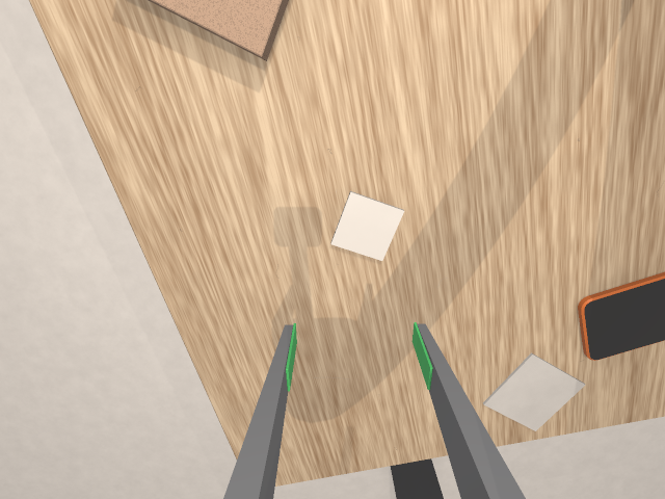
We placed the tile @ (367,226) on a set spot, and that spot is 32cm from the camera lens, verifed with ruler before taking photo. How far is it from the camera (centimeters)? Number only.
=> 32
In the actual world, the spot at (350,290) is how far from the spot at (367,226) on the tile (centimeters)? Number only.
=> 6.9
